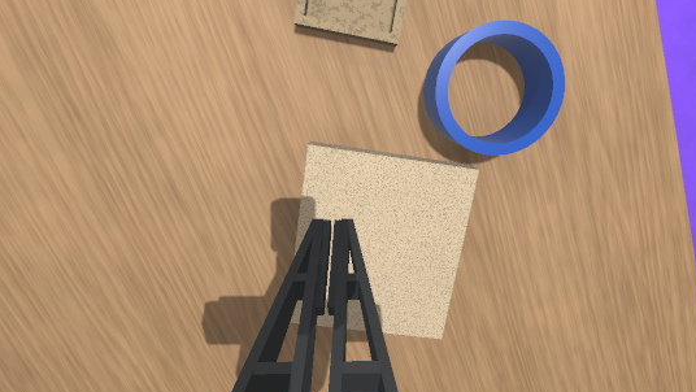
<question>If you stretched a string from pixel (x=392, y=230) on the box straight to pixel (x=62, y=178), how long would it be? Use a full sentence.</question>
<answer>The segment joining pixel (x=392, y=230) on the box and pixel (x=62, y=178) has a length of 10.9 inches.</answer>
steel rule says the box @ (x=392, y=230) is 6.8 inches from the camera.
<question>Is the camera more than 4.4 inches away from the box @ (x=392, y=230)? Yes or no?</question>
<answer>yes</answer>
